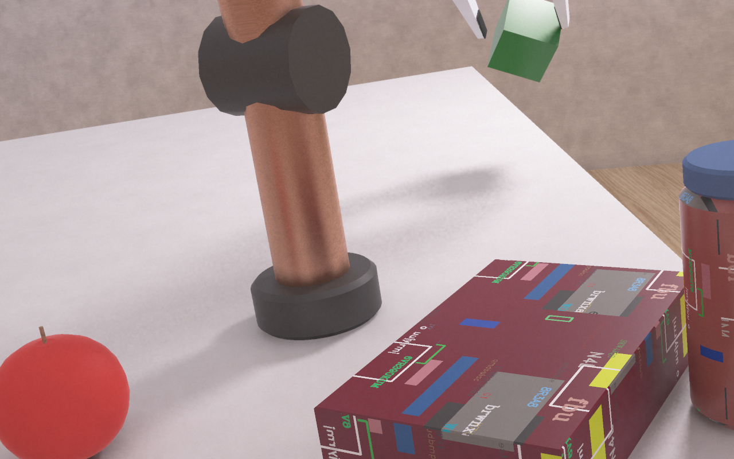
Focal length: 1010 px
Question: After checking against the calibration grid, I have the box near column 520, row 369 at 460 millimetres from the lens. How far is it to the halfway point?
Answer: That would be 230 millimetres.

